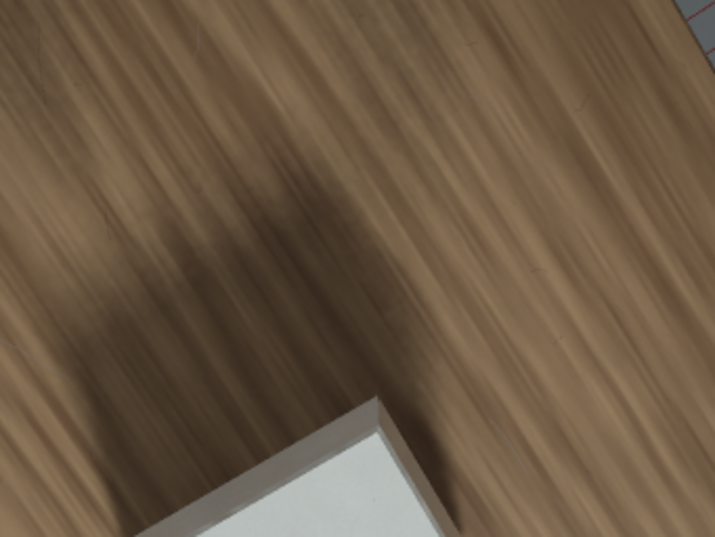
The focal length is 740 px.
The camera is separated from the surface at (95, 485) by 215 mm.
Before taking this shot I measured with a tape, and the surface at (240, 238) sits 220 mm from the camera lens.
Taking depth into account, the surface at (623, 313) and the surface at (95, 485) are 166 mm apart.
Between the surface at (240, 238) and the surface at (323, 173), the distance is 31 mm.
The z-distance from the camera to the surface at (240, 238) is 220 mm.
